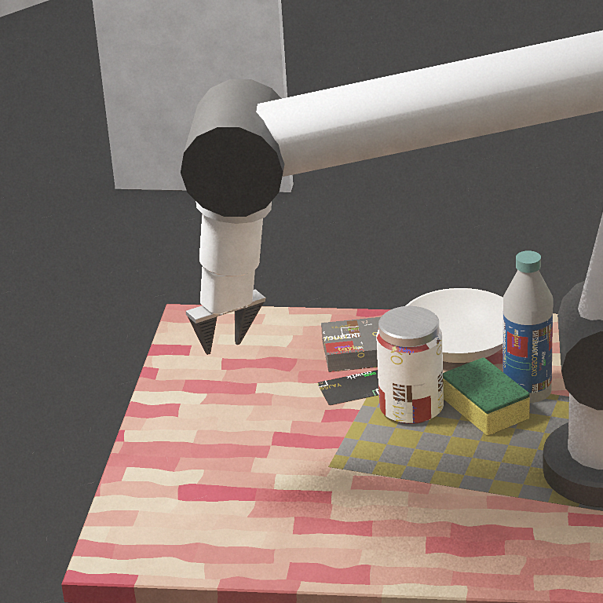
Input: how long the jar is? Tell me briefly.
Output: I'd put the jar at 0.14 m.
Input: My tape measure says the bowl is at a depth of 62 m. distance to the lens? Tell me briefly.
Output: It looks closer to 2.5 m, so I'd double-check that 62 m.
